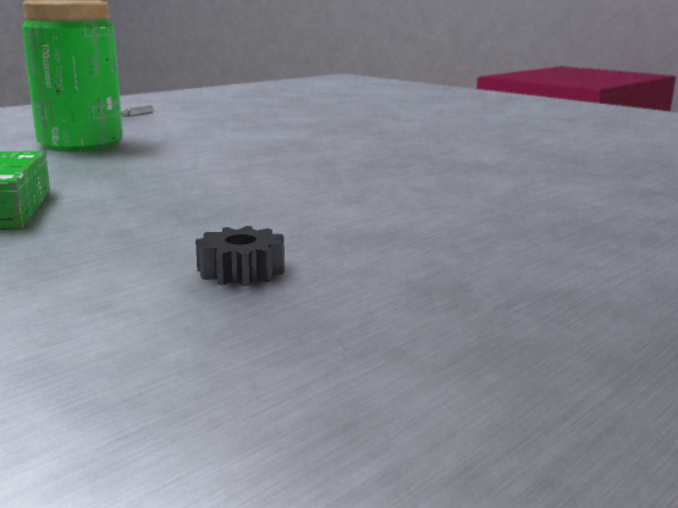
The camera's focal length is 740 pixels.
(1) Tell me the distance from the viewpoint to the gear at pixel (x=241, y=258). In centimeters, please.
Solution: Roughly 34.9 cm.
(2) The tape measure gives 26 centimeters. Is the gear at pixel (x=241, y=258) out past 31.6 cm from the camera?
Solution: no
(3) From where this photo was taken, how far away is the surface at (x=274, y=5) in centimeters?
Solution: Depth: 271.9 cm.
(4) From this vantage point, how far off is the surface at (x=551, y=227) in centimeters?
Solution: 33.3 cm from the camera.
